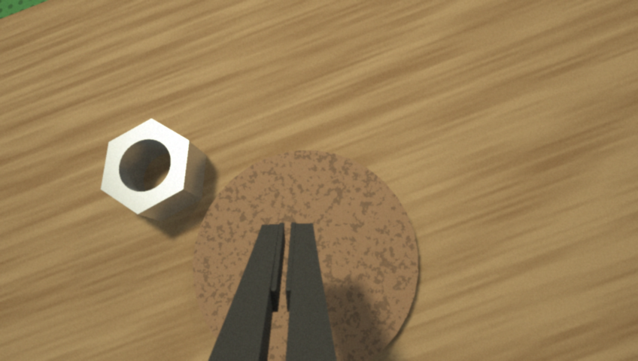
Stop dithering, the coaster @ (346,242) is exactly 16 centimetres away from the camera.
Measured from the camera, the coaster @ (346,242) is 16 centimetres away.
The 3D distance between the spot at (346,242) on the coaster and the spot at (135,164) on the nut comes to 10 centimetres.
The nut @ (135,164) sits 17 centimetres from the camera.
